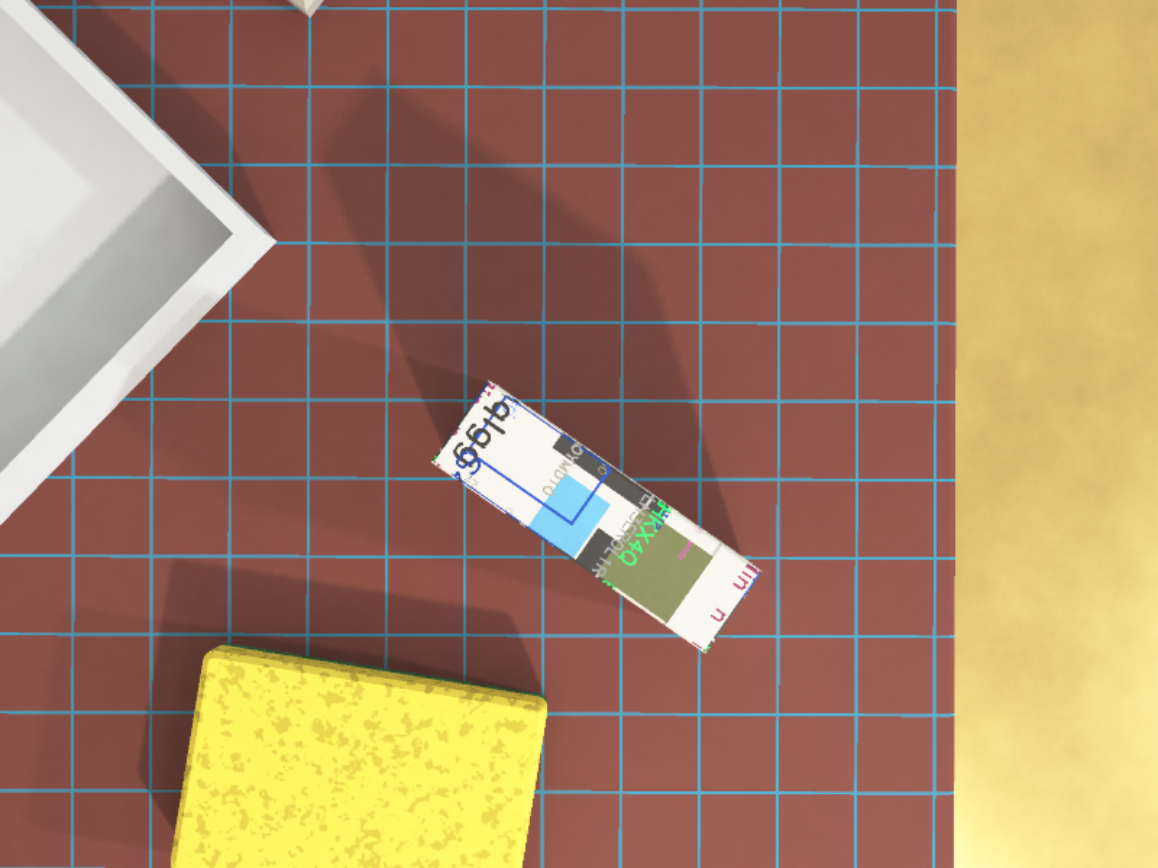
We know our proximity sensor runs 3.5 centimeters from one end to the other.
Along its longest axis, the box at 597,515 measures 9 centimeters.
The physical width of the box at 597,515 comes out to 2.7 centimeters.
